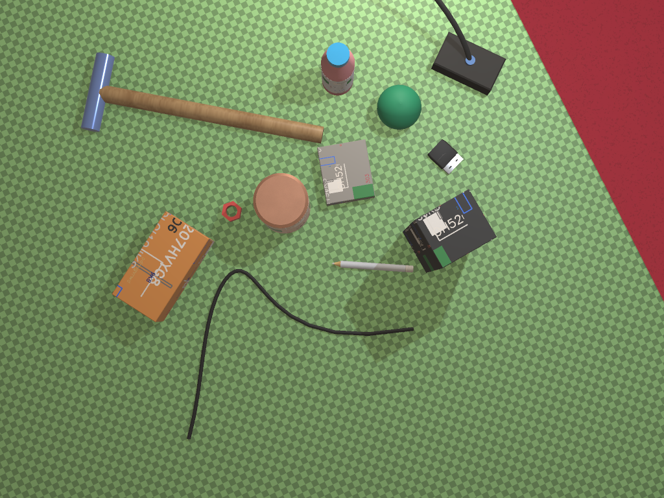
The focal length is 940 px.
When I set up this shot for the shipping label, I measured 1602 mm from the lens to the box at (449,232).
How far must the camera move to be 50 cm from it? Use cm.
110.2 cm
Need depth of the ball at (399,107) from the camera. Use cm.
181.4 cm
